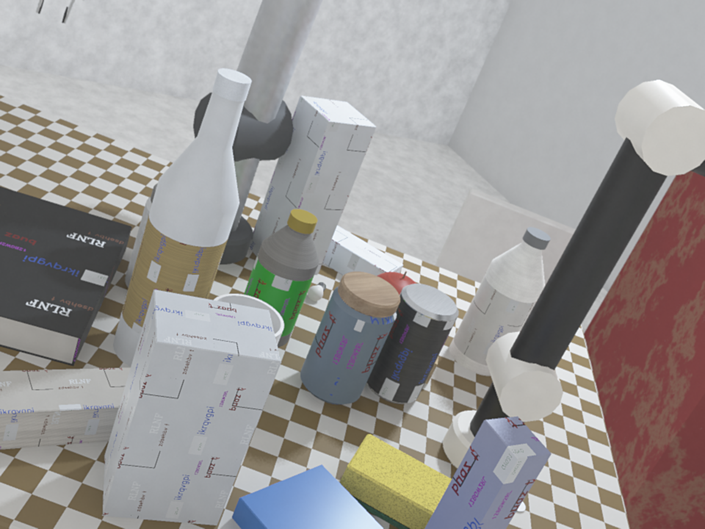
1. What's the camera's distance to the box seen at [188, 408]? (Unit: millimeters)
630 millimetres
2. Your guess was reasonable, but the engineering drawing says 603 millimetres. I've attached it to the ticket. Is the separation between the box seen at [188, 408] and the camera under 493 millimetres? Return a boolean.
False
